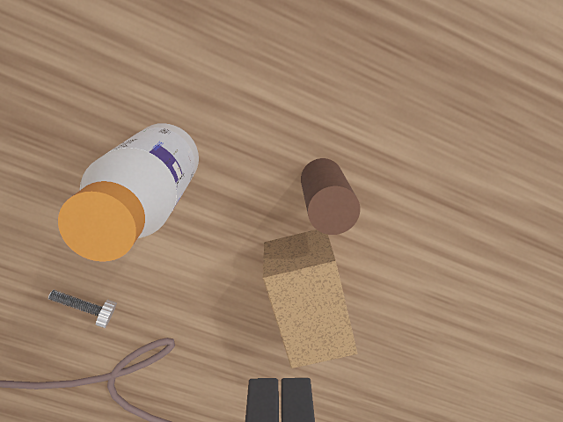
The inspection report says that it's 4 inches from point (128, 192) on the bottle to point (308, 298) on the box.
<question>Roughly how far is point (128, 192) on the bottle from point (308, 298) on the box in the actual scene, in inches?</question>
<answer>4</answer>
